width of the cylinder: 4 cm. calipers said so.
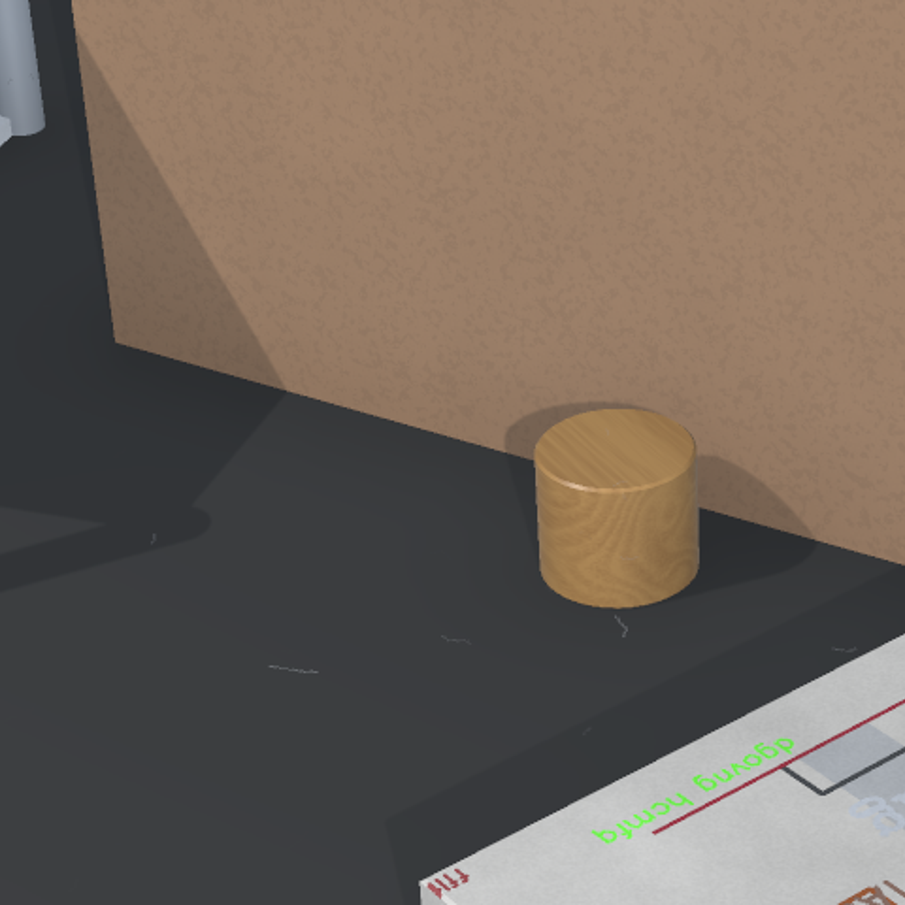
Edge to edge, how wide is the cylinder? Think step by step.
Actual span = 4.0 cm (given)
No estimate is needed, so the answer is 4.0 cm.
